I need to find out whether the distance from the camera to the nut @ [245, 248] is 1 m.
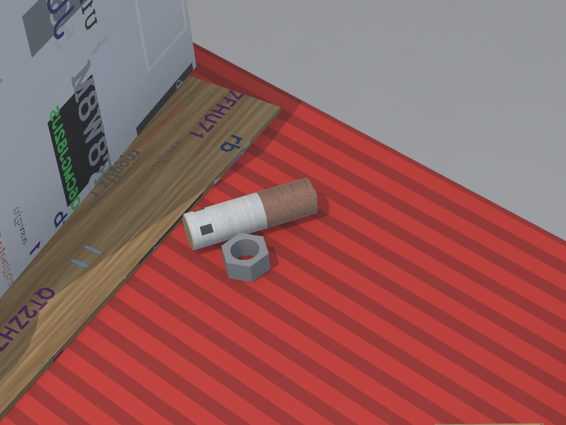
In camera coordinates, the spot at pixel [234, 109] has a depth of 0.65 m.
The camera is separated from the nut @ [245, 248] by 0.59 m.
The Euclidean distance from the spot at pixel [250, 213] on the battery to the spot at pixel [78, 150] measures 0.071 m.
